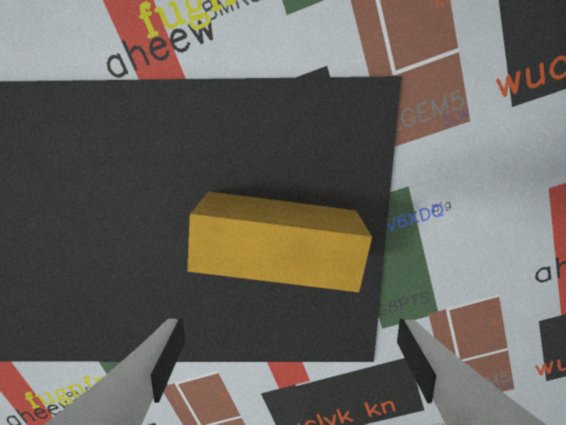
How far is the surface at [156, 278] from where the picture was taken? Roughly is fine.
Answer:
0.29 m
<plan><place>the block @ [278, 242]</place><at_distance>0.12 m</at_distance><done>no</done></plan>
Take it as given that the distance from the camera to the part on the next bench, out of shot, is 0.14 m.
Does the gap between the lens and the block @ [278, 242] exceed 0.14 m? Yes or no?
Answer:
Yes
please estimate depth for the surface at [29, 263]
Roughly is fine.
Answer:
0.28 m
